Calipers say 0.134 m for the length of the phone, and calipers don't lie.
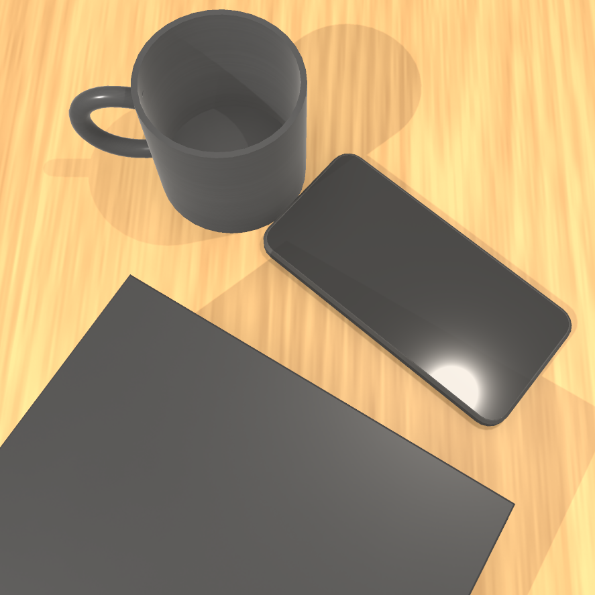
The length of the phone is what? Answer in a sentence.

The true length of the phone, not its pixel size, is 0.134 m.

